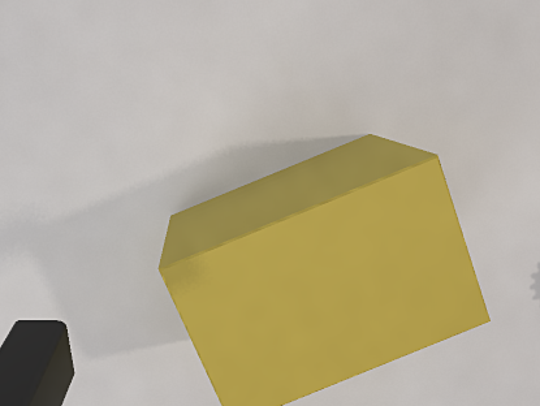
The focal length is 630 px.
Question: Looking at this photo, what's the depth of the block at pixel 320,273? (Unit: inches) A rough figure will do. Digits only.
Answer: 7

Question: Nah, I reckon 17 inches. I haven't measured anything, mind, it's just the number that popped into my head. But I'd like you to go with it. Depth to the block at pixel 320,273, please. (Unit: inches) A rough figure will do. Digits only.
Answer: 7

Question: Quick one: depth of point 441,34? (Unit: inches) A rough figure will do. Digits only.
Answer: 10

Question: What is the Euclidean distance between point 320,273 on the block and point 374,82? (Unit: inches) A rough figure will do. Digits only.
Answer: 4

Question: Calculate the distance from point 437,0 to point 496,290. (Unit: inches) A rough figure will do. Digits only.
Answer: 5

